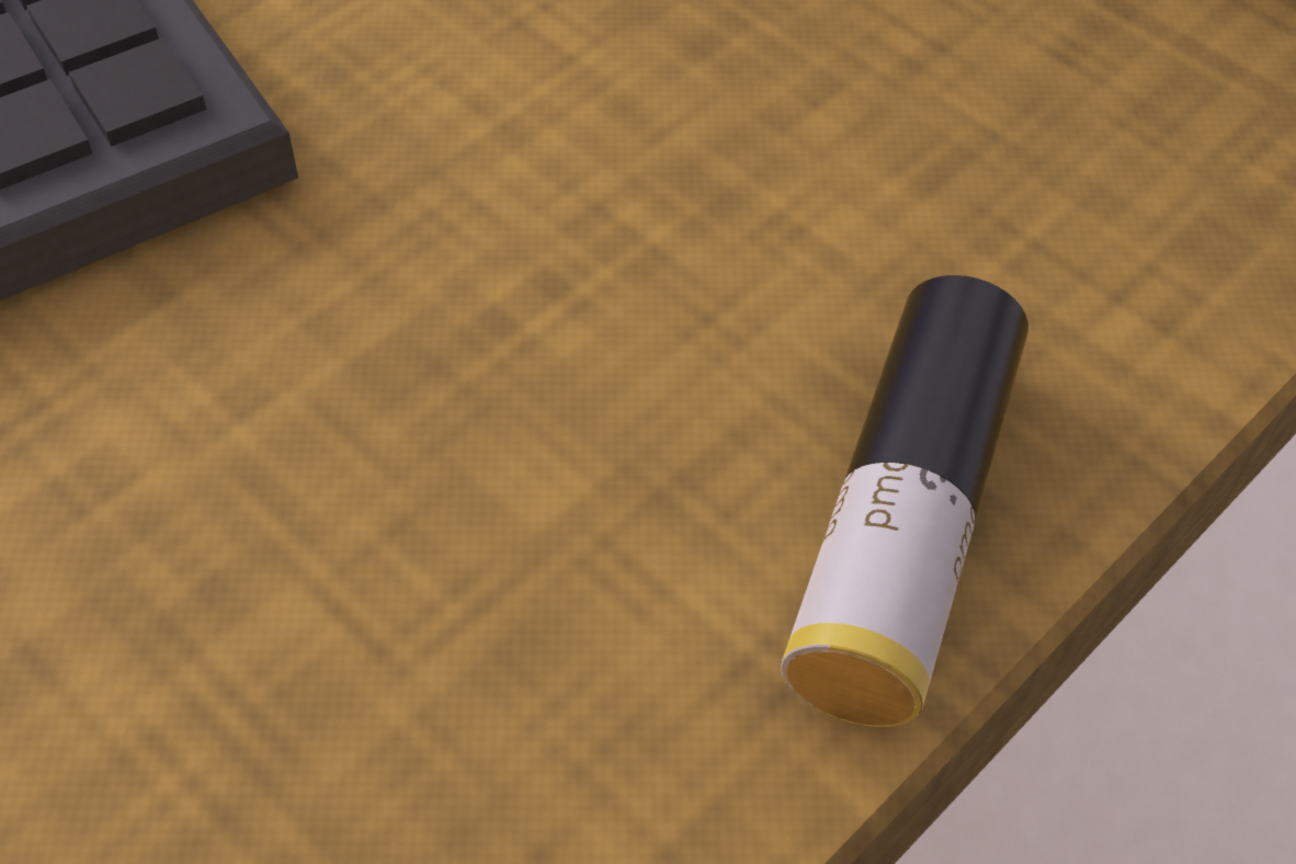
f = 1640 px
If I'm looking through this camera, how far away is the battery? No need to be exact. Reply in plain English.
The camera is 21 cm from the battery.
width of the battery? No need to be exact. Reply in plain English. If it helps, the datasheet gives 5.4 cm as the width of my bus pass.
Approximately 2 cm.
